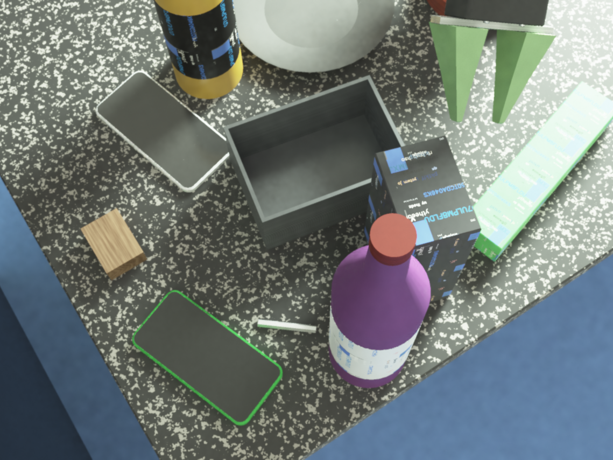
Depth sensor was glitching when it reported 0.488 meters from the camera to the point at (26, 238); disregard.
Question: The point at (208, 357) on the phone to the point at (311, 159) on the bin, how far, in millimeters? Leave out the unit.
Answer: 236

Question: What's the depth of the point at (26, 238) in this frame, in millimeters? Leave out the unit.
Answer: 1858

